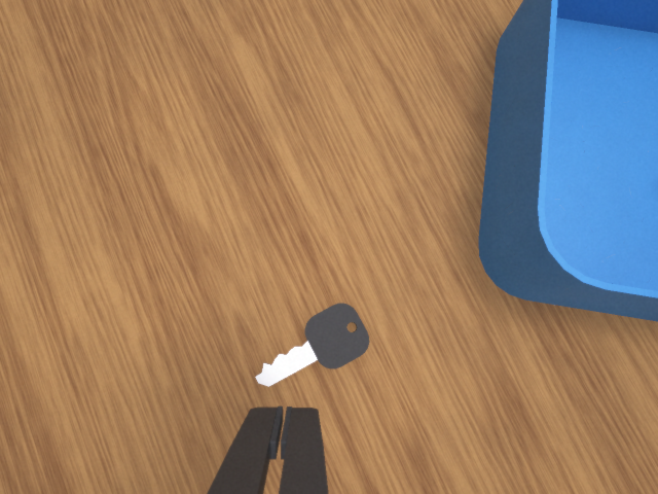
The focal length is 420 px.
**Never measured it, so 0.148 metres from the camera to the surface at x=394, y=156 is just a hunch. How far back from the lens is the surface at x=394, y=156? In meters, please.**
The camera sees the surface at x=394, y=156 at a depth of 0.185 metres.

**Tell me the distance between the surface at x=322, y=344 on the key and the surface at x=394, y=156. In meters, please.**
Measured in 3D, the distance from the surface at x=322, y=344 on the key to the surface at x=394, y=156 is 0.087 metres.

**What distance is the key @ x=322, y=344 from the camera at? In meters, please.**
The camera sees the key @ x=322, y=344 at a depth of 0.166 metres.

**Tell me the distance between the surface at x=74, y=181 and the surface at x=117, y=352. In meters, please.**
The Euclidean distance from the surface at x=74, y=181 to the surface at x=117, y=352 measures 0.076 metres.

